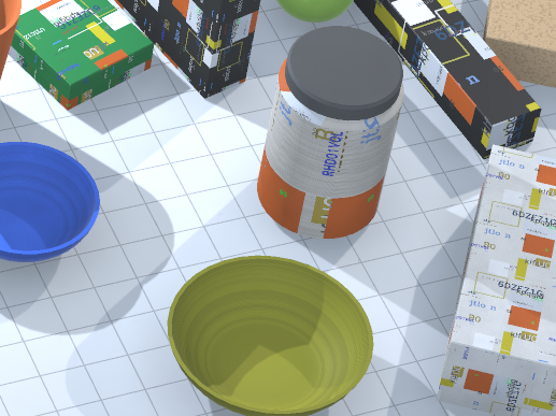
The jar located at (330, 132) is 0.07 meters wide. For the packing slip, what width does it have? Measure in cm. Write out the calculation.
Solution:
Physical span = 7.0 cm (your figure)
There's nothing to calculate: the width is 7.0 cm.
